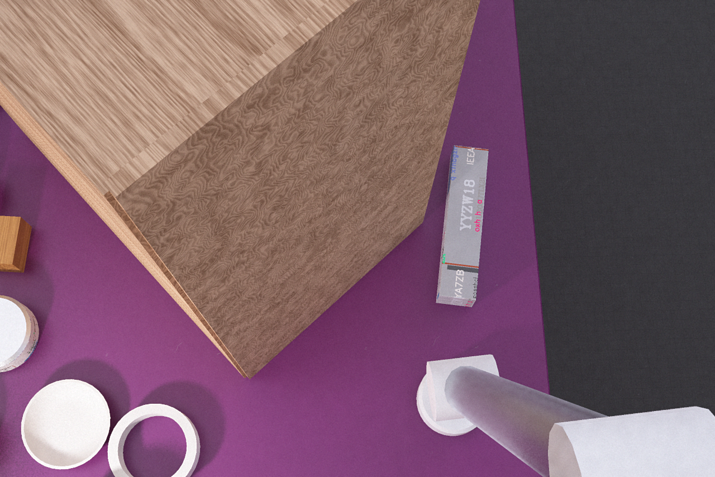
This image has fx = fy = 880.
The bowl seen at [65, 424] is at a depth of 0.993 metres.
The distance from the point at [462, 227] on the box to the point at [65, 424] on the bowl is 0.509 metres.
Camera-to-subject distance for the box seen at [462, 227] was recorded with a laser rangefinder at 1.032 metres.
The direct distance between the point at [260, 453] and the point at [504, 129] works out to 0.498 metres.
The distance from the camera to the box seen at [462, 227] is 1.032 metres.
